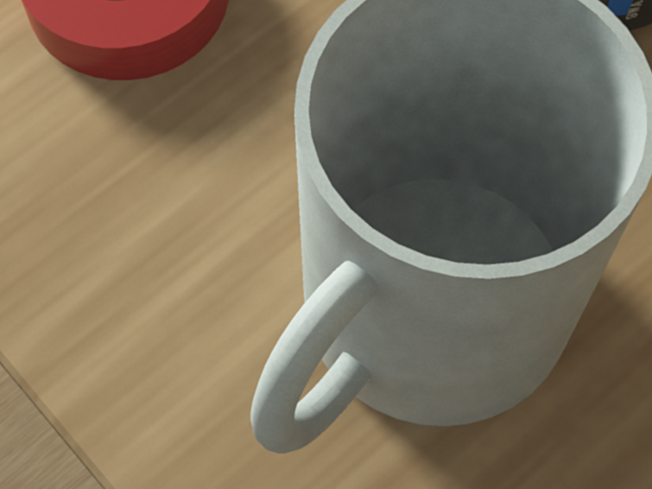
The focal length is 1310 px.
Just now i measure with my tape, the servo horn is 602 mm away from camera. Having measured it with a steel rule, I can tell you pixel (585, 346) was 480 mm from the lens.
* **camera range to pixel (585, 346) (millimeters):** 480
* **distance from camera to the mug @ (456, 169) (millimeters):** 493
